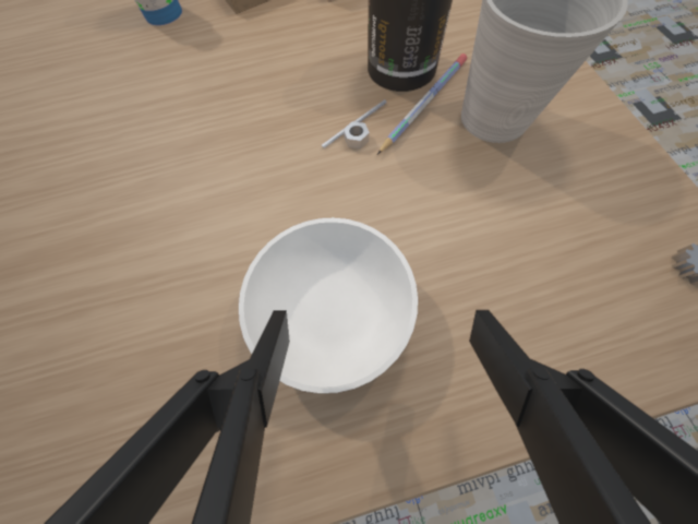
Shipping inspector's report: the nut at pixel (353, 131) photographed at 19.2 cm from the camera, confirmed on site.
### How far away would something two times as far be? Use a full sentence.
Going by the figure you gave, it's 38.4 cm.

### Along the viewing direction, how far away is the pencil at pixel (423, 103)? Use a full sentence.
Measured from the camera, the pencil at pixel (423, 103) is 19.5 cm away.

